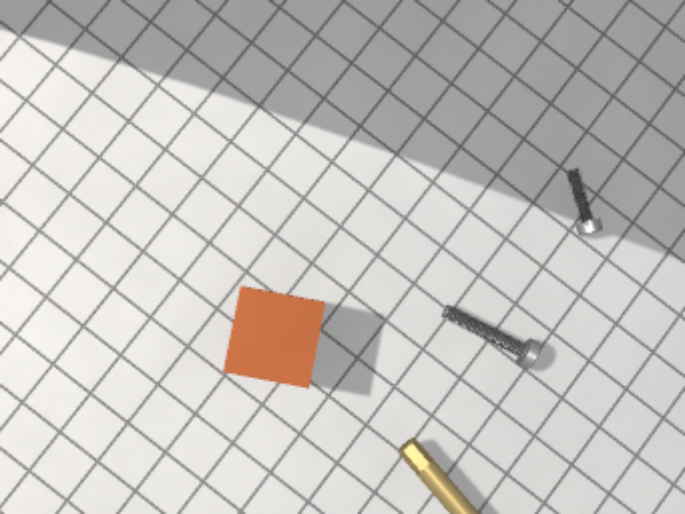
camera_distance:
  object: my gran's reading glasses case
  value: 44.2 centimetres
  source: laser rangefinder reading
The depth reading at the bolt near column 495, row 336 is 31.1 centimetres.
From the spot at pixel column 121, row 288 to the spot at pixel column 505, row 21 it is 18.1 centimetres.
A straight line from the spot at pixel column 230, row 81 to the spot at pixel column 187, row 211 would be 5.3 centimetres long.
